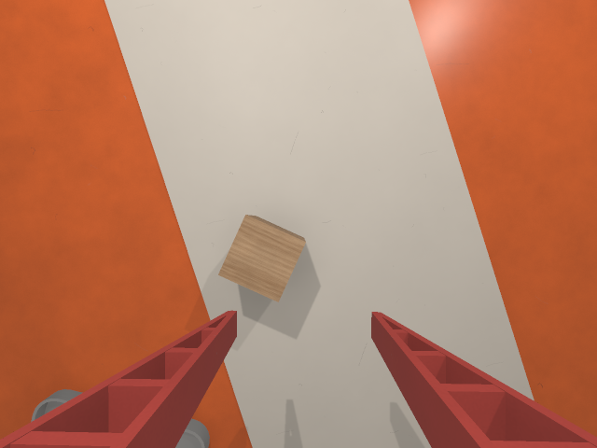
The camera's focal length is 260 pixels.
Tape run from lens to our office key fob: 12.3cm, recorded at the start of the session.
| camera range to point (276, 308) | 25cm |
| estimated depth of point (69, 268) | 25.1cm |
